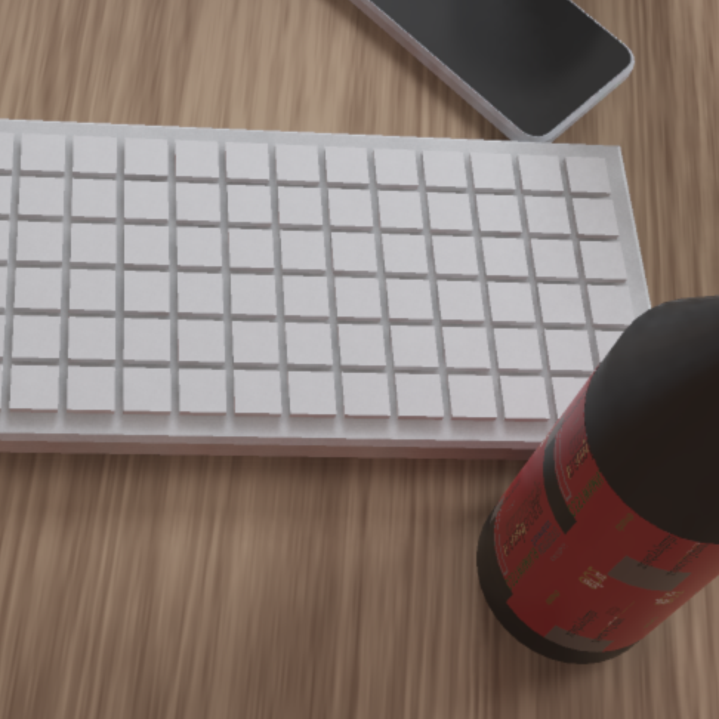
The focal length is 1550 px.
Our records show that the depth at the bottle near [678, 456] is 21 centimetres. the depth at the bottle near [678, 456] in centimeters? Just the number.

21

